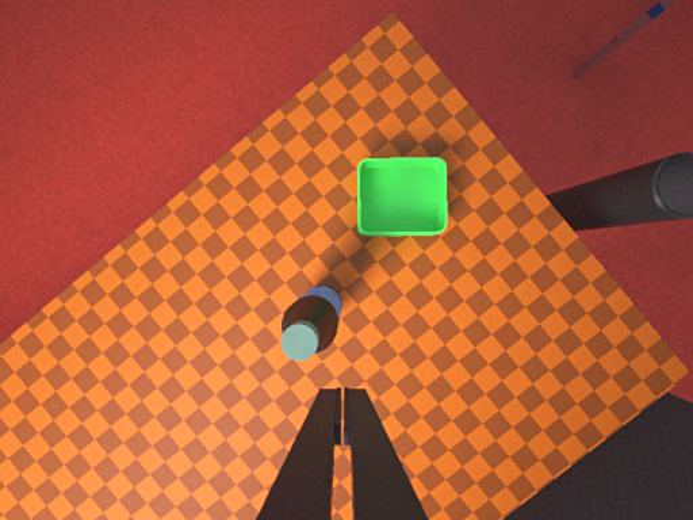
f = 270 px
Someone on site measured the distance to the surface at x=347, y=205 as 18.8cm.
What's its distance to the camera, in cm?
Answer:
18.8cm
